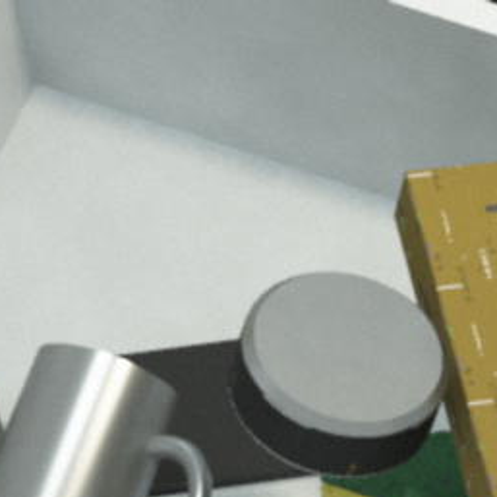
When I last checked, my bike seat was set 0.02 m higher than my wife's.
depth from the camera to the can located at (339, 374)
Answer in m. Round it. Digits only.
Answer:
1.7
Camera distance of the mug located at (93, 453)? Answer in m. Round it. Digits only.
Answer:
1.8
